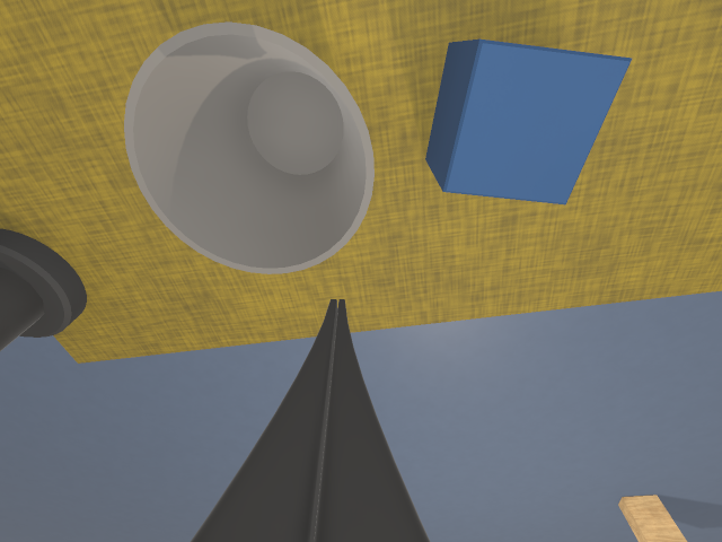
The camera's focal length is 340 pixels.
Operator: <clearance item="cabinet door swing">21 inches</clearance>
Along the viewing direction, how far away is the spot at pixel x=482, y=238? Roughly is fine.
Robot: approx. 9 inches
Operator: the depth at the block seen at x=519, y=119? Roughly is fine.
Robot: approx. 6 inches
